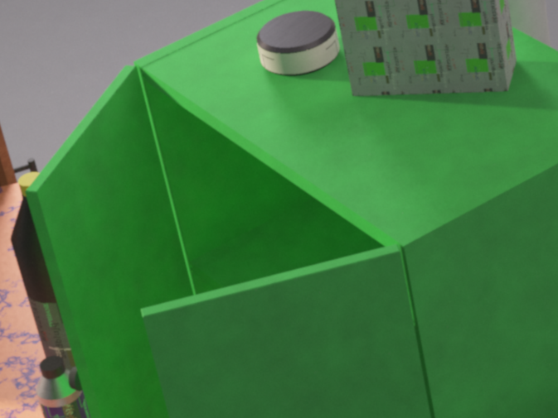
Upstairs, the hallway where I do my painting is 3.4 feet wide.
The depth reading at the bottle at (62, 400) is 9.1 feet.
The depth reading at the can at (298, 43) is 7.8 feet.
